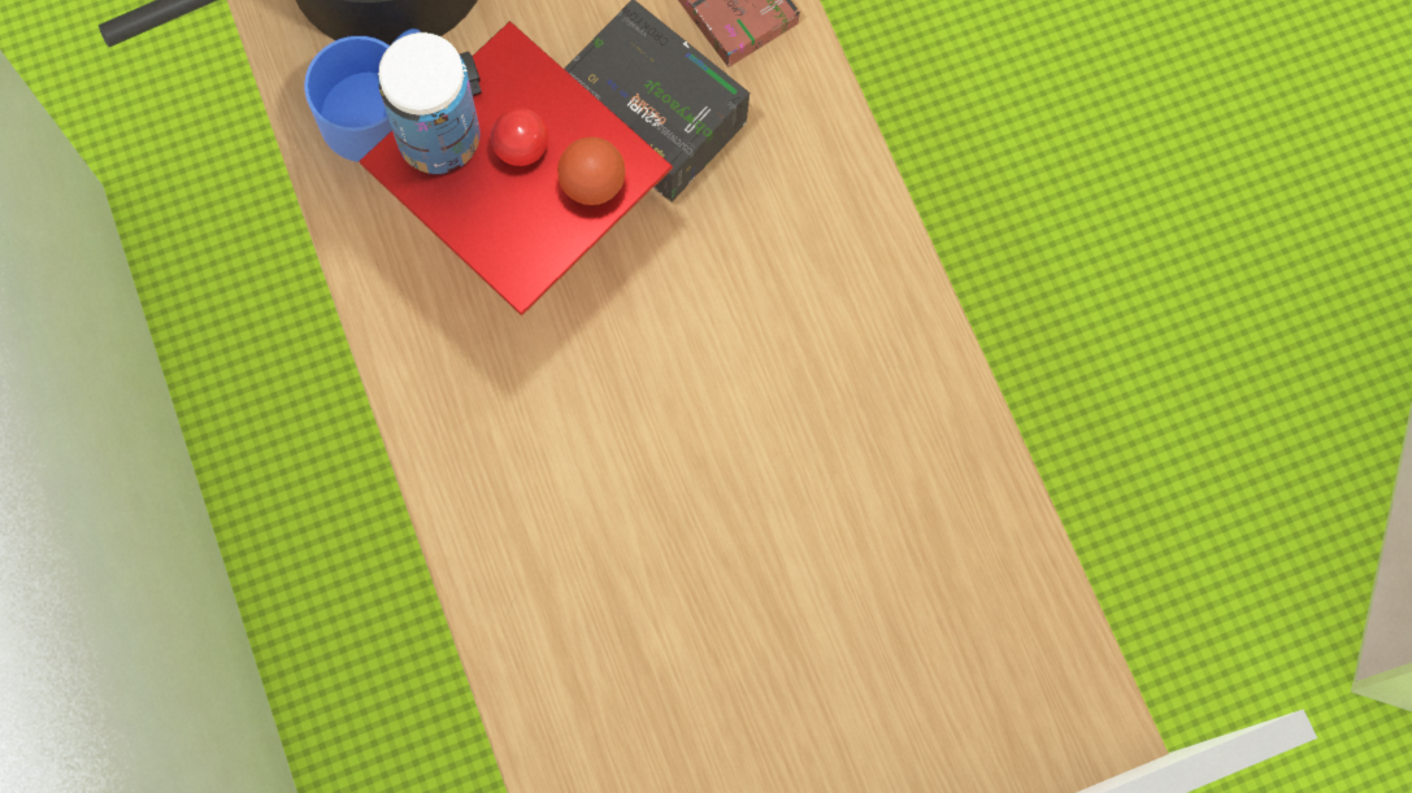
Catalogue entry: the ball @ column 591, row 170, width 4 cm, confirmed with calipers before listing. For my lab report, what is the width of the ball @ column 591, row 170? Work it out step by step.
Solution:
Real span ≈ 4.0 cm (given)
There's nothing to calculate: the width is 4.0 cm.
